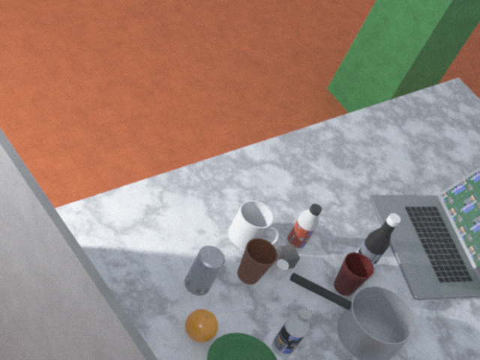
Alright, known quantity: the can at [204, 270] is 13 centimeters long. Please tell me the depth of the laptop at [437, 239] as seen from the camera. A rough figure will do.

281 centimeters

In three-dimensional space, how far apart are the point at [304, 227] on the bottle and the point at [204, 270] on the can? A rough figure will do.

34 centimeters

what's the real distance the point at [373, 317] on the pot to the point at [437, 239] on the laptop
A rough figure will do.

39 centimeters

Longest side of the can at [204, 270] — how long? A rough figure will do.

13 centimeters

